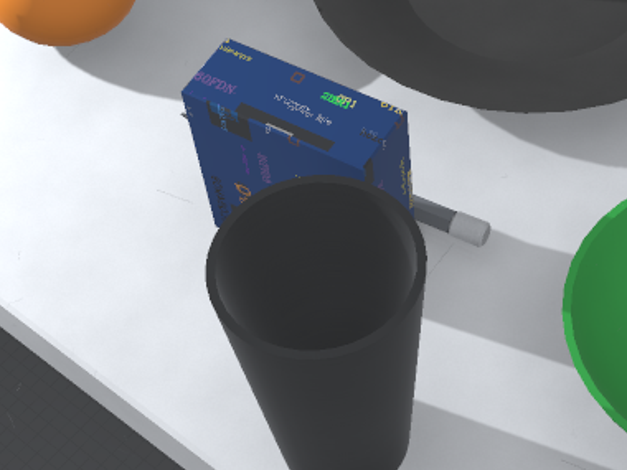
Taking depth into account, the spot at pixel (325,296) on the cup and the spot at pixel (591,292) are 0.099 metres apart.
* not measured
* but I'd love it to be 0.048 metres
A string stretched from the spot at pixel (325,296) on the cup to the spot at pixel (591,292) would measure 0.099 metres.
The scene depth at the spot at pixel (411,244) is 0.438 metres.
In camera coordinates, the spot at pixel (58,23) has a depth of 0.609 metres.
